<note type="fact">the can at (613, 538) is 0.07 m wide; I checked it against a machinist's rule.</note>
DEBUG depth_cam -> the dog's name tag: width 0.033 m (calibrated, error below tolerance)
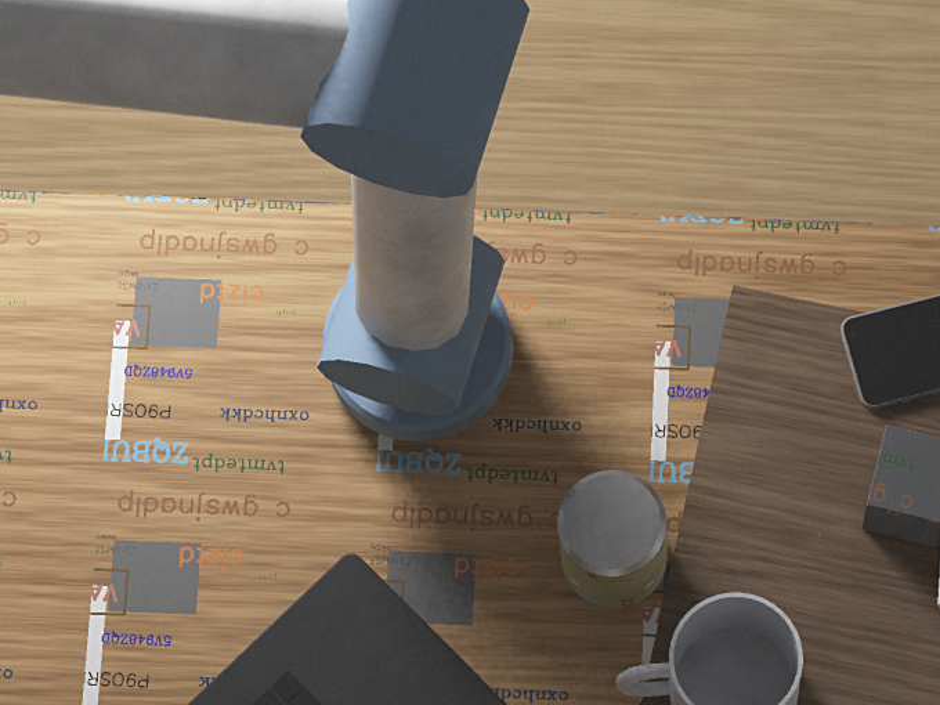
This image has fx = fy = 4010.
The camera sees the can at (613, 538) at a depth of 2.64 m.
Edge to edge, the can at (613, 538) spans 0.07 m.
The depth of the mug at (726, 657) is 2.71 m.
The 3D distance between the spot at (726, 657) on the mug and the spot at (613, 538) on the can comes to 0.14 m.
